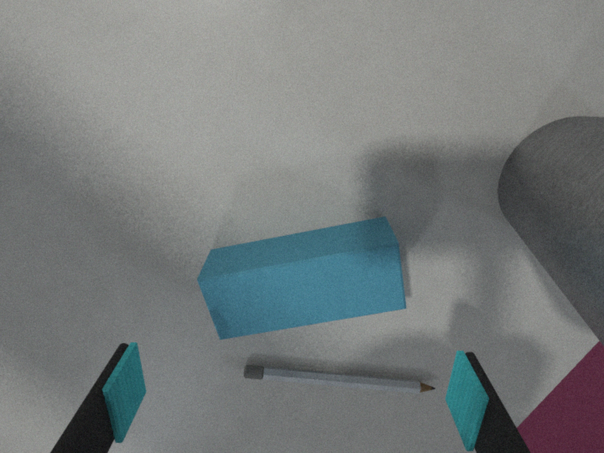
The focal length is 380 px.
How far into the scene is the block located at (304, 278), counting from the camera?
6.5 in
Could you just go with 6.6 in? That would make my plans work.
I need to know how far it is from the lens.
6.5 in
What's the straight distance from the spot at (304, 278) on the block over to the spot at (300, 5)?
4.3 in
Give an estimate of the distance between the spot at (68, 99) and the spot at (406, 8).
5.7 in
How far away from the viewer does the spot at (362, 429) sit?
9.8 in
